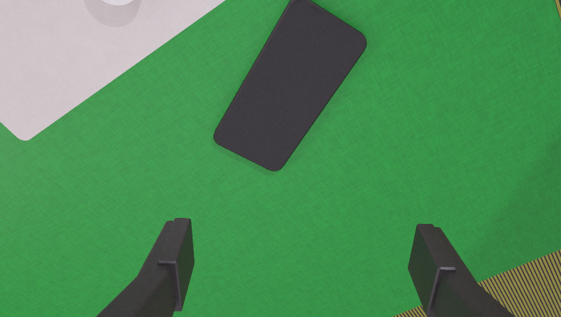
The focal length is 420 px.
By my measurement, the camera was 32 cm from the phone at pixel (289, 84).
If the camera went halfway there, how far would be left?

16 cm

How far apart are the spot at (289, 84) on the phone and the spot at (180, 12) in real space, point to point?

9.2 cm

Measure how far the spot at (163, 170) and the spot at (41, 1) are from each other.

15.4 cm

